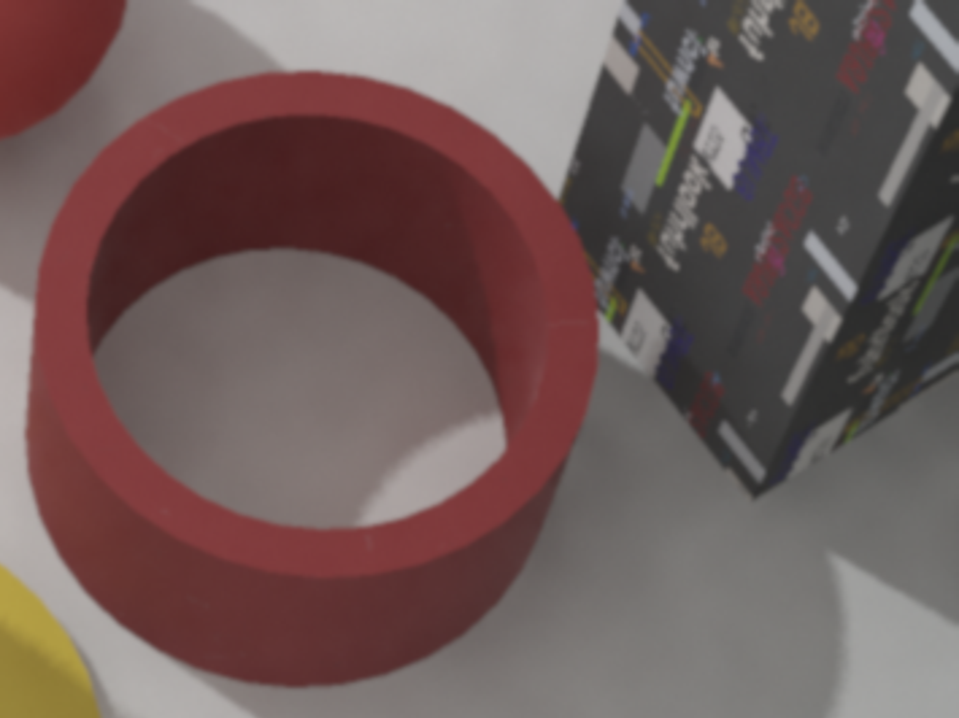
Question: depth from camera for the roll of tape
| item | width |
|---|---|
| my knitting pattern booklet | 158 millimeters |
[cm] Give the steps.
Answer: True size ≈ 9.0 cm
Opposite edges: (34, 345), (584, 414)
Size in pixels = √((584 − 34)² + (414 − 345)²) = 554 px
Focal length ≈ 3890 px
Distance from the camera = focal length × true size ÷ size in pixels = 3890 × 9.0 ÷ 554 = 63.2 cm
